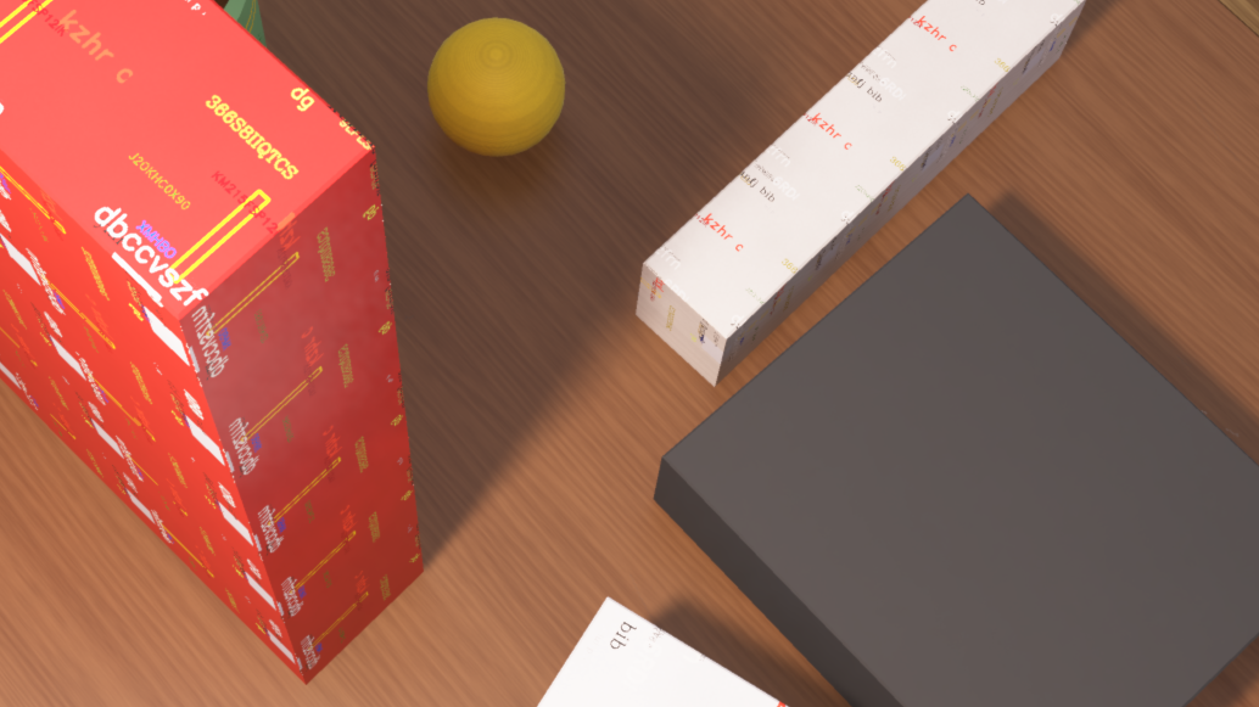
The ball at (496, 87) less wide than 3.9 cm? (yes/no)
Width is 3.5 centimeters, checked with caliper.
Yes.
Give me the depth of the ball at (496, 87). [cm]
57.8 cm.
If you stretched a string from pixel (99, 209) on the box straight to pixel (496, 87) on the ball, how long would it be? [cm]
24.7 cm
